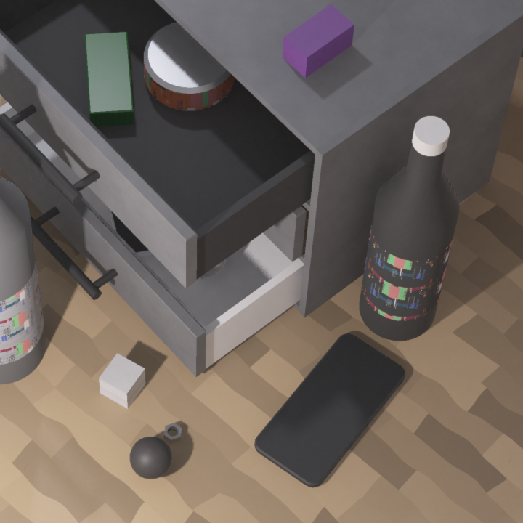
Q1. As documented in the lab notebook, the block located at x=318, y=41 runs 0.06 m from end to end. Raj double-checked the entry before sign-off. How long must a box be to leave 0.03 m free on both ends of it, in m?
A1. 0.12 m.

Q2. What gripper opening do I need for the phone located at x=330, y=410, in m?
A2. 0.07 m.

